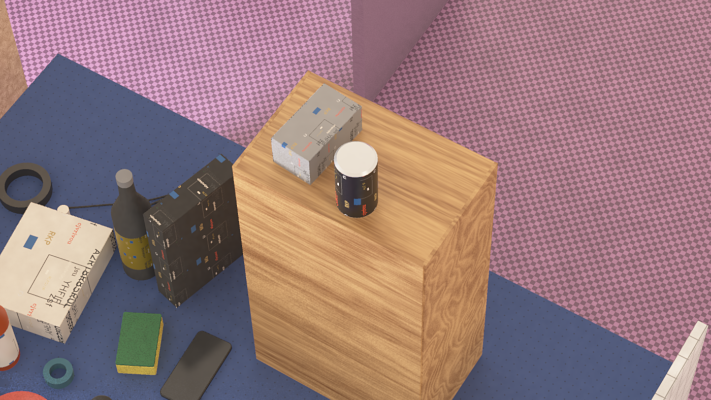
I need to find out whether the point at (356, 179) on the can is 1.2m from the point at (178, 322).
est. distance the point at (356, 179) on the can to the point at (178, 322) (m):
0.8
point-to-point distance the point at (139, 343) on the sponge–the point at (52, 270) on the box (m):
0.2
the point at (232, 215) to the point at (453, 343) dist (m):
0.5
